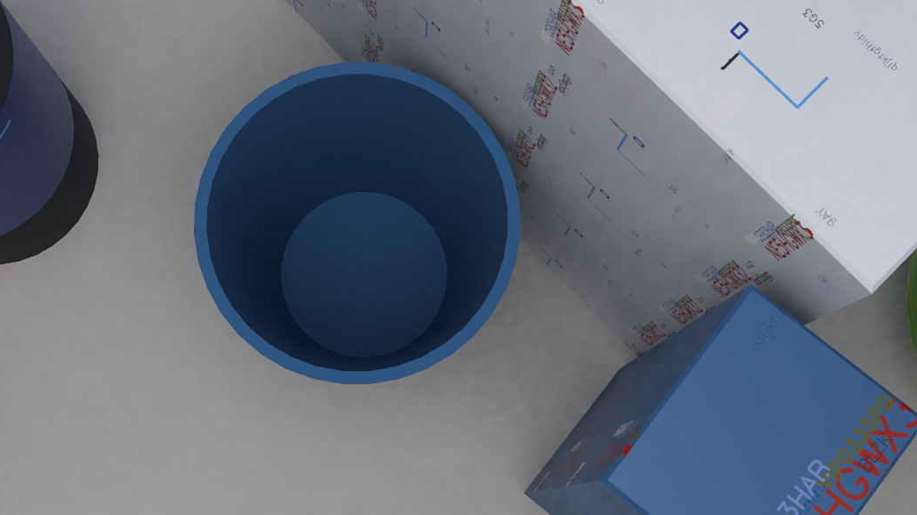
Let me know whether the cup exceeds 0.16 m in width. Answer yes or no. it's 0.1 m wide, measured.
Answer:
no
